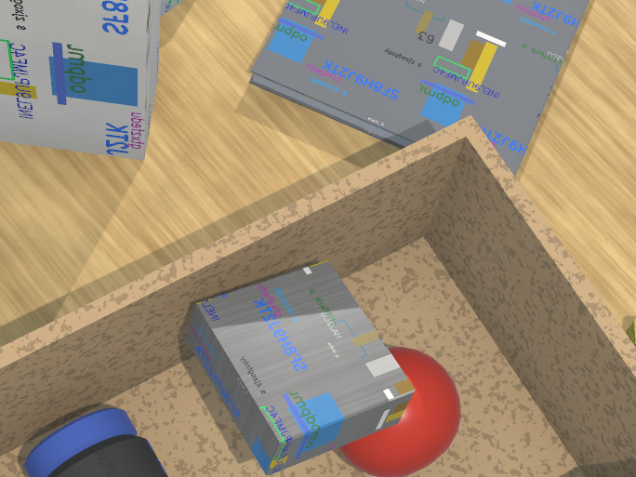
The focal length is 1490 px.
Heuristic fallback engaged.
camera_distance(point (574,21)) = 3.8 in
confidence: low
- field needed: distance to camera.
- 35.1 in
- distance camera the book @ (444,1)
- 35 in
